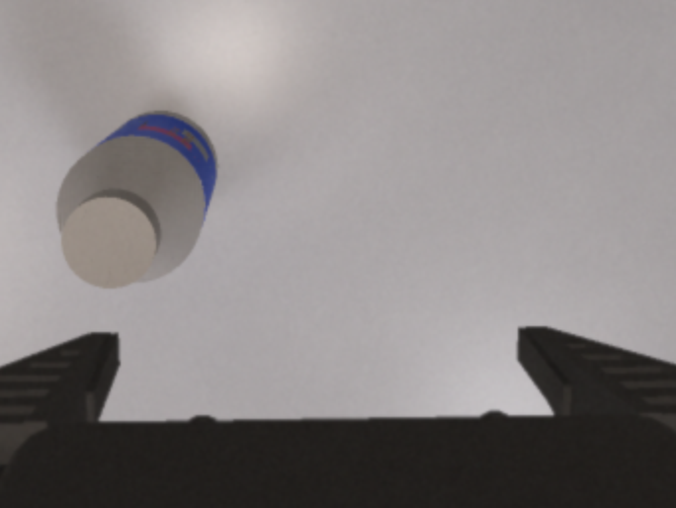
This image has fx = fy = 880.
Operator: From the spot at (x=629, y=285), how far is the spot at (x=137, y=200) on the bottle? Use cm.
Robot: 26cm
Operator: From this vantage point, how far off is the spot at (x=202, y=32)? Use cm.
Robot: 38.9cm
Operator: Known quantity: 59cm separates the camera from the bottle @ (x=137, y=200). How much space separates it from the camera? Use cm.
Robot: 59cm
